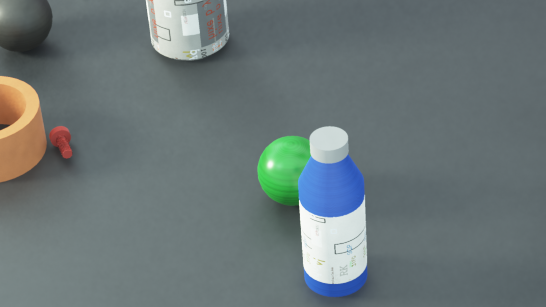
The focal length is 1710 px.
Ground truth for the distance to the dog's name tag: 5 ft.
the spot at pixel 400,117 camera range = 5 ft.
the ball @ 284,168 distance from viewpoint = 5 ft.
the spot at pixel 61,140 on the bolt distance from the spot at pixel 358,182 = 1 ft.
